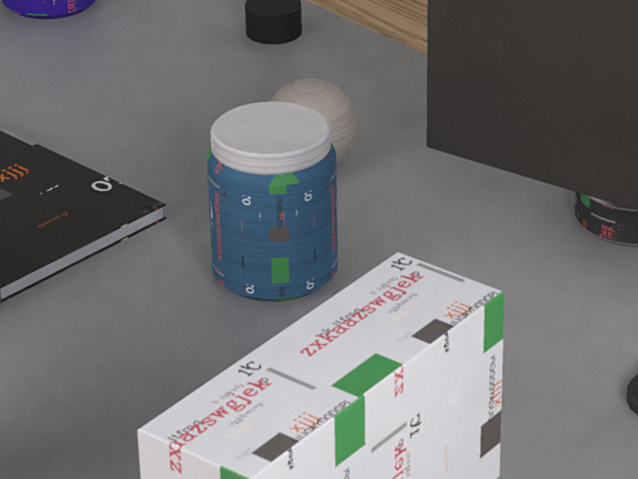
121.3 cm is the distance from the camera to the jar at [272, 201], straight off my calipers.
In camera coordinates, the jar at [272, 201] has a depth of 121.3 cm.
